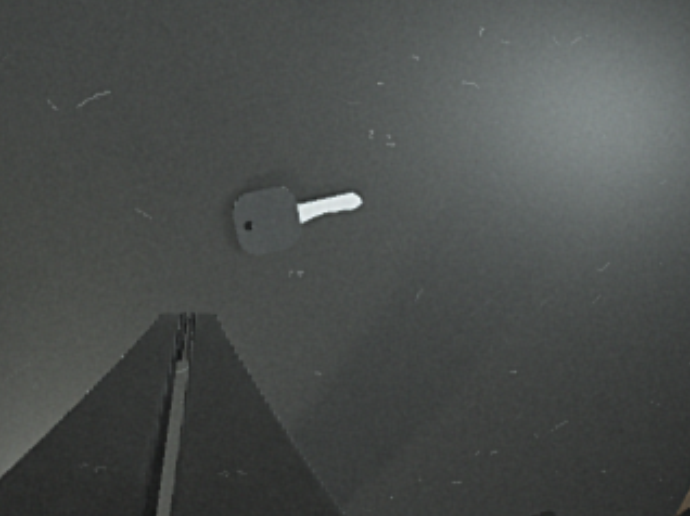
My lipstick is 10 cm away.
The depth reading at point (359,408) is 23 cm.
